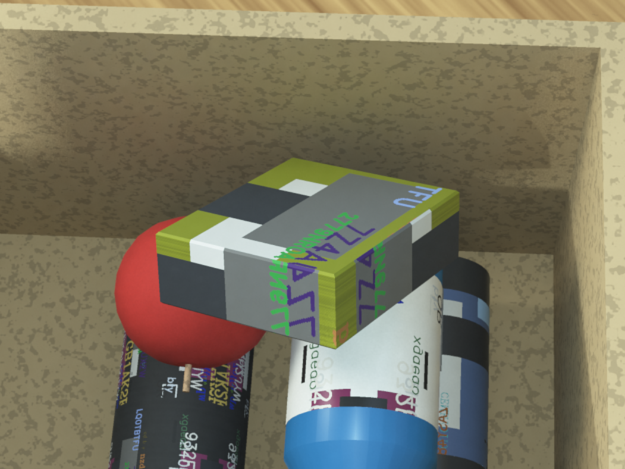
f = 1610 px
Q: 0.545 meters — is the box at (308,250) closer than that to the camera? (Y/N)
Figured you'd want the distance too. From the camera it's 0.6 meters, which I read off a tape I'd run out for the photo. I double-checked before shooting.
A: N
